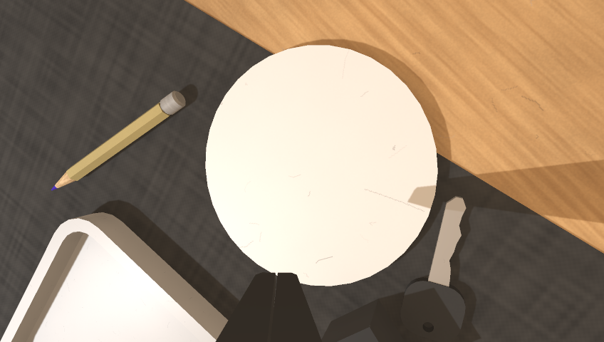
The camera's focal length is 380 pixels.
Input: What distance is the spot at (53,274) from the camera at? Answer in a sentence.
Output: I'd estimate 7.8 inches.
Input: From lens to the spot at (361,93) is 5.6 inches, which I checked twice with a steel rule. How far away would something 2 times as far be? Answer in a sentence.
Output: Going by the figure you gave, it's 11.2 inches.
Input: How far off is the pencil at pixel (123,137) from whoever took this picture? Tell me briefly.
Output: Depth: 6.9 inches.
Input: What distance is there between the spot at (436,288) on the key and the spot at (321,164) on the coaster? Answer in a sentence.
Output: It comes to 2.5 inches.
